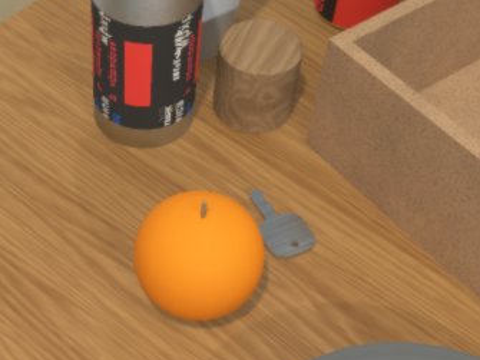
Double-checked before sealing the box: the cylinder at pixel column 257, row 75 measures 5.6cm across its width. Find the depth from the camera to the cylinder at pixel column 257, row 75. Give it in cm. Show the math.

Actual span = 5.6 cm, as given
Edge pixels: (216, 69), (295, 82)
Apparent span = √((295 − 216)² + (82 − 69)²) = 80 px
Focal length ≈ 940 px
Distance from the camera = focal length × actual span / apparent span = 940 × 5.6 / 80 = 65.8 cm
